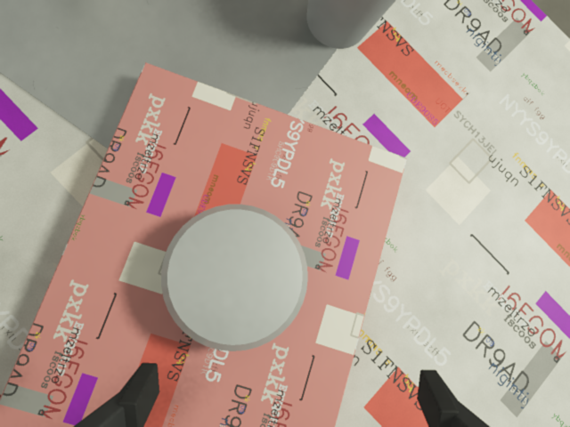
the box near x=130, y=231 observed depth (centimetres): 26.6
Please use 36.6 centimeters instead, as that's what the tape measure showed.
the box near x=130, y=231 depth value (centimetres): 36.6
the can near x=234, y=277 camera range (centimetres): 32.6
